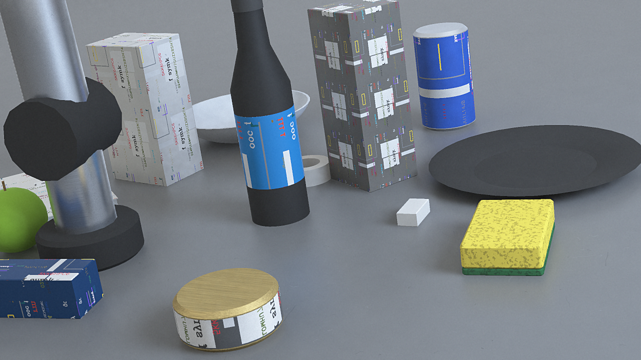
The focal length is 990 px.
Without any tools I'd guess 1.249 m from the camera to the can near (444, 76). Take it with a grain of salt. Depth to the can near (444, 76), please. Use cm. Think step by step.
Real size: about 6.4 cm
Edge pixels: (417, 79), (471, 74)
Size in the image = sqrt((471 - 417)^2 + (79 - 74)^2) = 54 px
Distance = focal length * real size / size in the image = 990 * 6.4 / 54 = 117.3 cm
